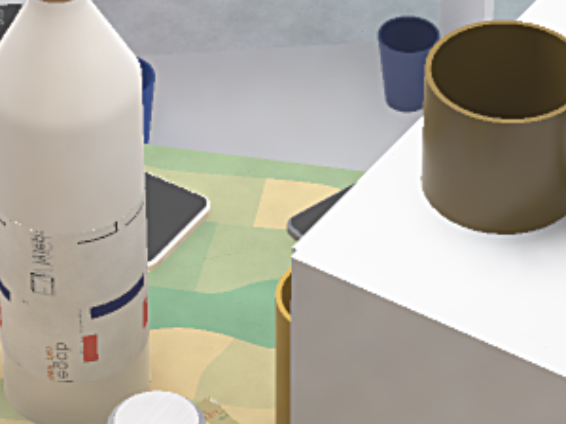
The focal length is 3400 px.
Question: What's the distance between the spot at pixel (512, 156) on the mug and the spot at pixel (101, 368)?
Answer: 0.34 m

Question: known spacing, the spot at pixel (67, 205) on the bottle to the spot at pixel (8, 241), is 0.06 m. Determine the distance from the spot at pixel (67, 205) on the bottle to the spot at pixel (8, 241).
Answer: 0.06 m

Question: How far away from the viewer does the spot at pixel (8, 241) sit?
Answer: 2.12 m

